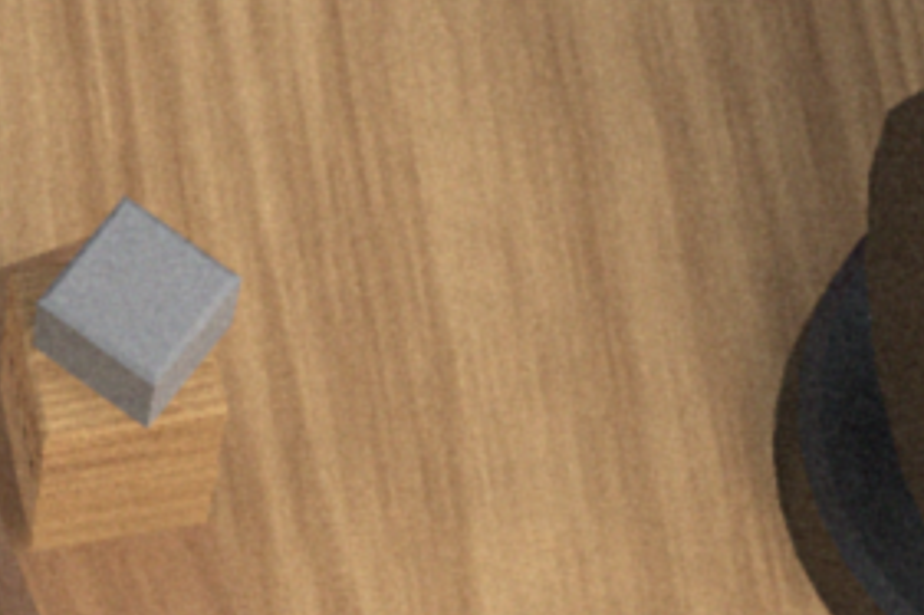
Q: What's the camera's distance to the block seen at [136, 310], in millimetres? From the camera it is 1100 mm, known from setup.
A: 1100 mm
